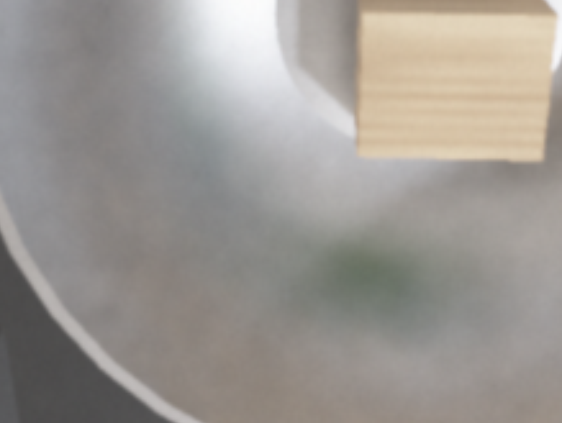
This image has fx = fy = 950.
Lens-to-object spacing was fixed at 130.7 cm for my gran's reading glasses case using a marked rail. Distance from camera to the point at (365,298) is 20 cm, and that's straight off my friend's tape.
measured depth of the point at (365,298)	20 cm
